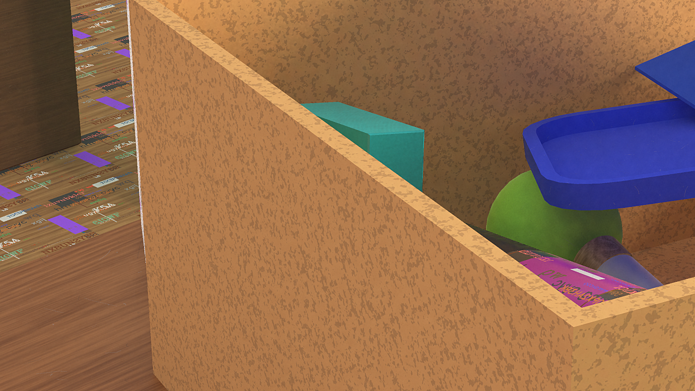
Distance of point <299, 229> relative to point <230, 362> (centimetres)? 13.5 cm
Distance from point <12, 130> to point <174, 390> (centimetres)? 192.6 cm
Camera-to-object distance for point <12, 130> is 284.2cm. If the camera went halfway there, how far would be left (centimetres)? 142.1 cm
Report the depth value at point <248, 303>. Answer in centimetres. 85.1 cm
